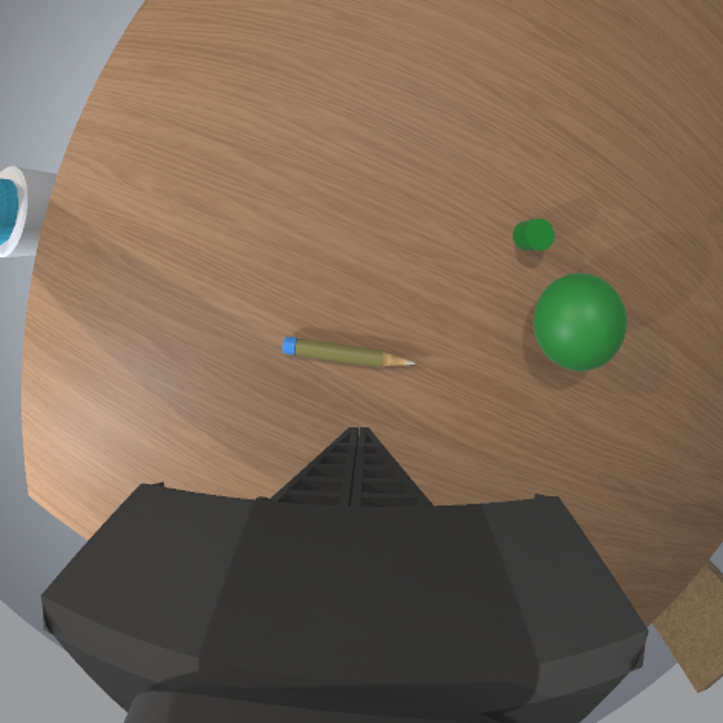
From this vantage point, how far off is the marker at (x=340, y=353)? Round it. 0.25 m
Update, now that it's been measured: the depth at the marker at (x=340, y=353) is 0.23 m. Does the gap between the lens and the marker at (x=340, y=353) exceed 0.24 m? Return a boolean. false
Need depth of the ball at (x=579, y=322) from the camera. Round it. 0.17 m
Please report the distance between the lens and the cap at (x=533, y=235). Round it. 0.19 m
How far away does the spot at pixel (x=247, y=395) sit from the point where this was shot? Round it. 0.25 m
